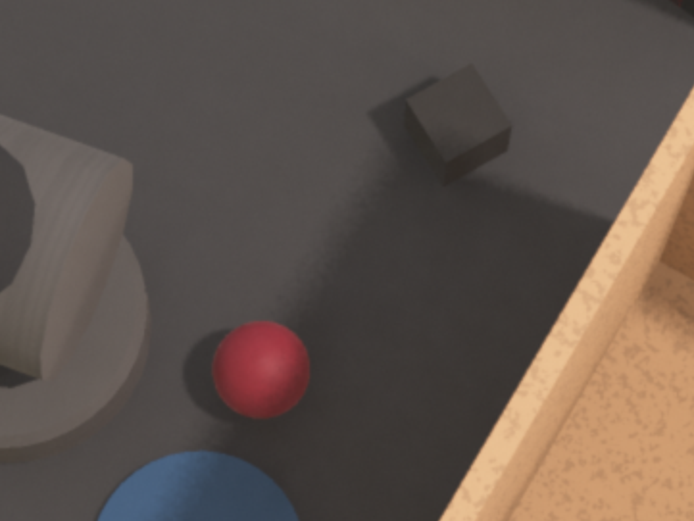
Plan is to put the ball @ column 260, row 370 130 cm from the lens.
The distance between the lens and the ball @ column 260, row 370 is 103.3 cm.
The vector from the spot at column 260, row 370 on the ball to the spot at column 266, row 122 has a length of 12.6 cm.
